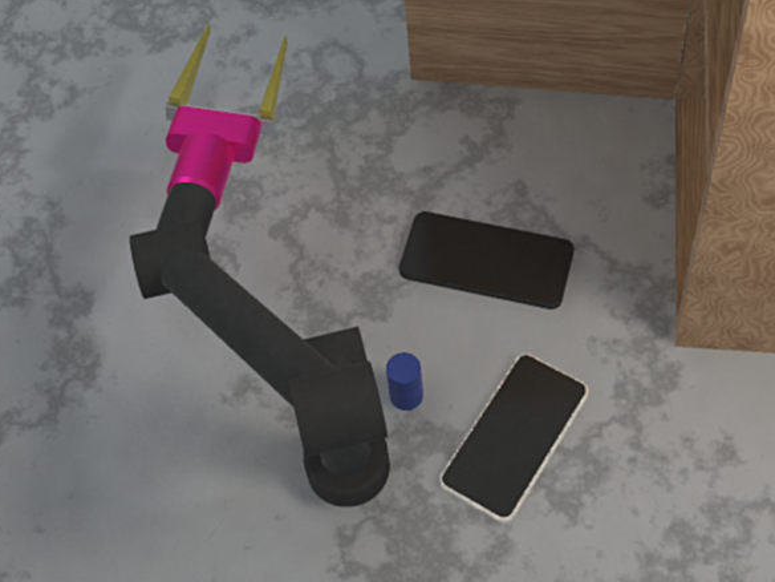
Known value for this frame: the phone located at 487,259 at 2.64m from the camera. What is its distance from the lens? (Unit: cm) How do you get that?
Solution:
Distance from the camera ≈ 264.0 cm (your figure)
So the depth is 264.0 cm.
